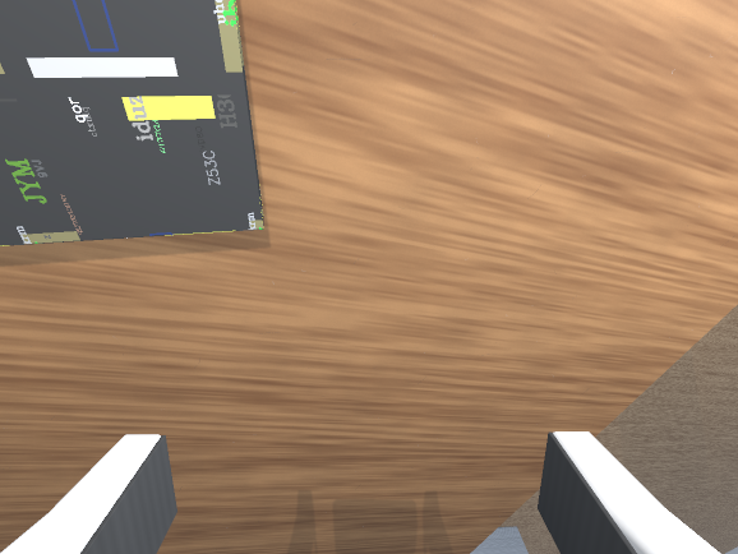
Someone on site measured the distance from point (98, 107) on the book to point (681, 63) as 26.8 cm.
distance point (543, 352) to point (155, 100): 31.3 cm
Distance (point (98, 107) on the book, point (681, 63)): 26.8 cm
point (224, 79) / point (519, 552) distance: 269 cm
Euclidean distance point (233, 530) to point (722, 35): 53.9 cm
